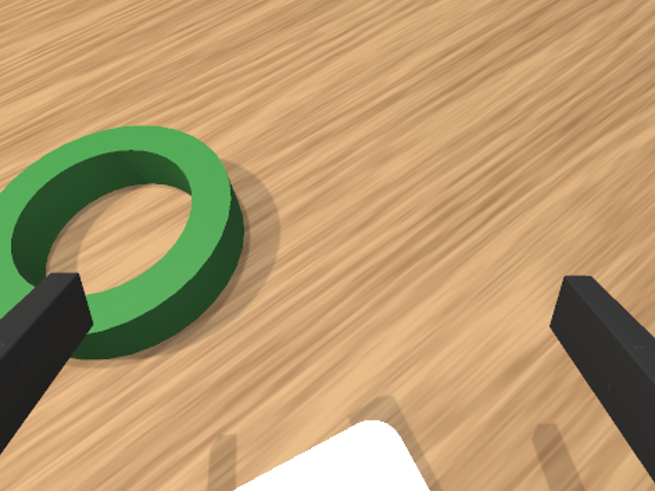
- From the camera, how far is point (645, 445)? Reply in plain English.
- I'd say 7.3 cm.
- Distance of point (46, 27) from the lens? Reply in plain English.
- That's 33 cm.
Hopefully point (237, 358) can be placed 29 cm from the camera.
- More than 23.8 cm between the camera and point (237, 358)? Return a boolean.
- false
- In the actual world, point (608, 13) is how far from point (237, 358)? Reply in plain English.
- Around 29.7 cm, point to point.
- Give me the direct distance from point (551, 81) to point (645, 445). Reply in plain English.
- About 22.9 cm apart.
